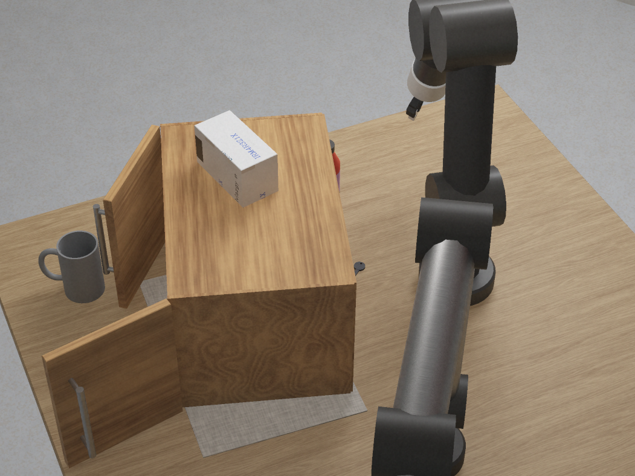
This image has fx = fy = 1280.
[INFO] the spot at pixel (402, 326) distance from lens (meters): 2.08
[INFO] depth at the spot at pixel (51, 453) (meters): 2.9
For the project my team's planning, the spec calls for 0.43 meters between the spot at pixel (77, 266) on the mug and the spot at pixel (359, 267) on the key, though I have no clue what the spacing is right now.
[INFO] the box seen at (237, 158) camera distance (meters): 1.89
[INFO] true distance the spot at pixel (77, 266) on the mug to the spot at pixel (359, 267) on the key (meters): 0.47
